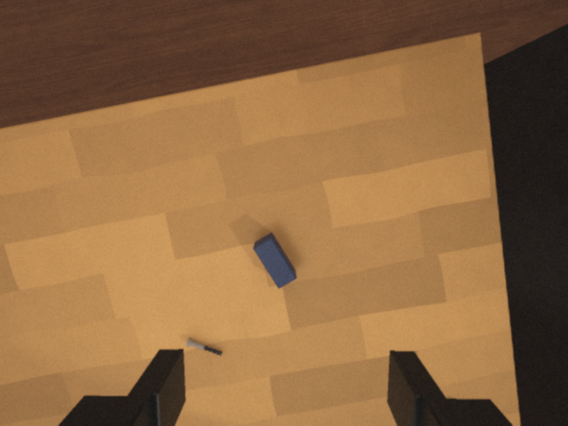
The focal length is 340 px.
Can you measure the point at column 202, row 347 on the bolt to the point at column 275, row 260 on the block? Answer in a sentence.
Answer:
Between the point at column 202, row 347 on the bolt and the point at column 275, row 260 on the block, the distance is 13.7 centimeters.
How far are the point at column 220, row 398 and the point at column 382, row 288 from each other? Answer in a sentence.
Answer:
The point at column 220, row 398 and the point at column 382, row 288 are 23 centimeters apart.
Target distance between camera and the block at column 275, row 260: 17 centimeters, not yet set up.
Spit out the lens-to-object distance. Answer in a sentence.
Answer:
The distance between the lens and the block at column 275, row 260 is 34.5 centimeters.
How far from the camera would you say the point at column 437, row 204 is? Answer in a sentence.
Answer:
The point at column 437, row 204 has a depth from the camera of 36.9 centimeters.
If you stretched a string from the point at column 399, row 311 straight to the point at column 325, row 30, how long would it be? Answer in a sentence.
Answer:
From the point at column 399, row 311 to the point at column 325, row 30 it is 113.2 centimeters.
